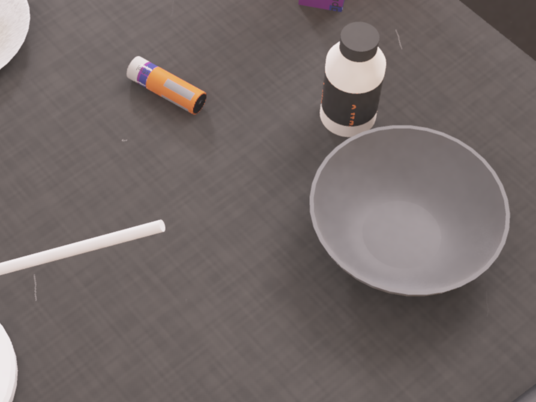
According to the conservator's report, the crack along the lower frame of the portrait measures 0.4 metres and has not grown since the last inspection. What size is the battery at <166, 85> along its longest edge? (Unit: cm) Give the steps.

Depth: about 89.6 cm
Opposite edges: (130, 65), (202, 105)
Size in pixels = sqrt((202 - 130)^2 + (105 - 65)^2) = 82 px
Focal length: about 1060 px
True size = depth * size in pixels / focal length = 89.6 * 82 / 1060 = 6.9 cm
